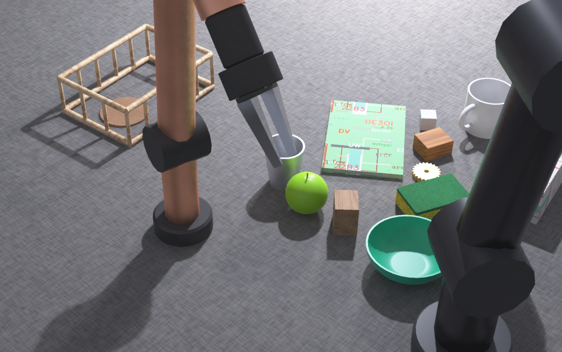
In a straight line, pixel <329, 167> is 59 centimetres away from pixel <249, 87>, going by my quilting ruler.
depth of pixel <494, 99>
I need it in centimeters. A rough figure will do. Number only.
173
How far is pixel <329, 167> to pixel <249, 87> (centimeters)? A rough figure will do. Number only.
59
